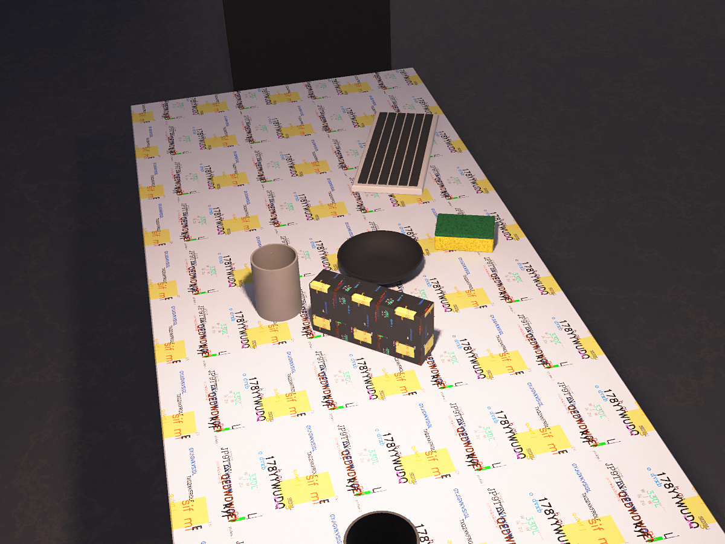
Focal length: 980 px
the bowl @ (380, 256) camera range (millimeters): 1638
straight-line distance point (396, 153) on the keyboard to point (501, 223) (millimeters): 291
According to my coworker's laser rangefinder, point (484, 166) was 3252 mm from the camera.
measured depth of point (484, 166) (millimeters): 3252
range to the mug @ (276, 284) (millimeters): 1437
